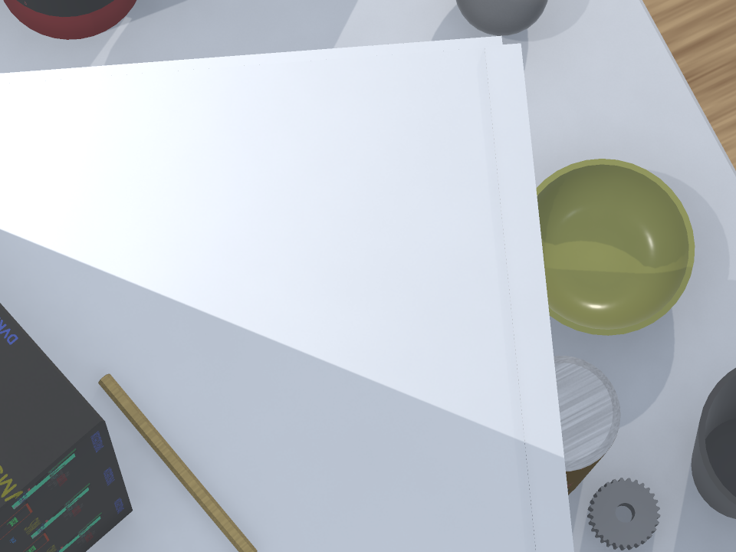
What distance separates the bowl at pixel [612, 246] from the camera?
144.5 centimetres
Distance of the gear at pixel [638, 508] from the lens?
141.1 centimetres
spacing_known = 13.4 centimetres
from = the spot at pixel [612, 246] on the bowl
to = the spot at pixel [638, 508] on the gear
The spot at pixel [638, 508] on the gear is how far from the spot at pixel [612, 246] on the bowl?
13.4 centimetres
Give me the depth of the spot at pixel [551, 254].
144.4 centimetres
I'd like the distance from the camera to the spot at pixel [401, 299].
102.8 centimetres
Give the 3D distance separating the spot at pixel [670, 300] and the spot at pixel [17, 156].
47.9 centimetres
